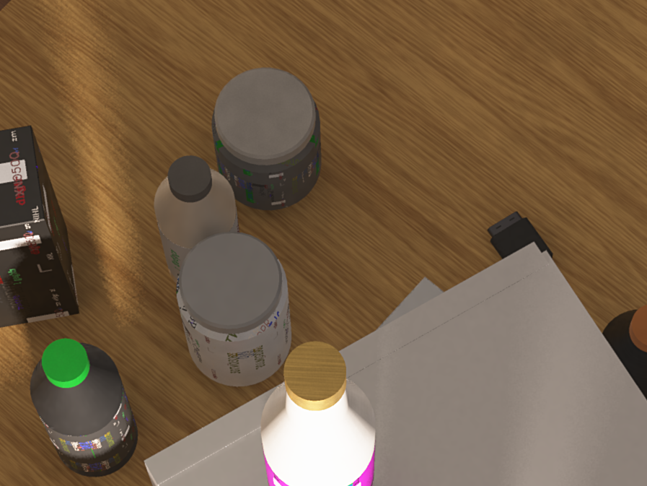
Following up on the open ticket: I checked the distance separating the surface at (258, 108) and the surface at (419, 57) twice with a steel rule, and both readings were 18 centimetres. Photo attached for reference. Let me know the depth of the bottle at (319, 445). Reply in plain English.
The depth is 103 centimetres.

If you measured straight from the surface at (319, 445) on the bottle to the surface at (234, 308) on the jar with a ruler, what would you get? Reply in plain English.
Straight line: 39 centimetres.

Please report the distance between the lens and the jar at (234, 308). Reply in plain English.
The depth is 141 centimetres.

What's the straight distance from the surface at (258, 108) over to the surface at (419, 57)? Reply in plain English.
It's 18 centimetres, as stated.

